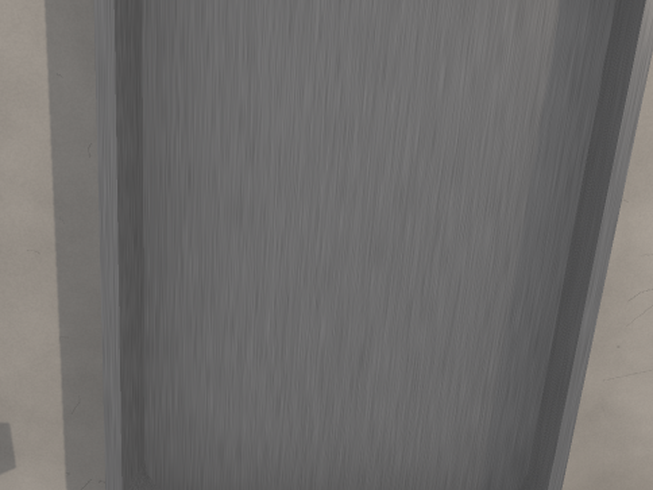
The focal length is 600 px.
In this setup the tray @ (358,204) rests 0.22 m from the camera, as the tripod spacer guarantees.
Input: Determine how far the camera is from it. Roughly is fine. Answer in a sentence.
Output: The tray @ (358,204) is at a depth of 0.22 m.
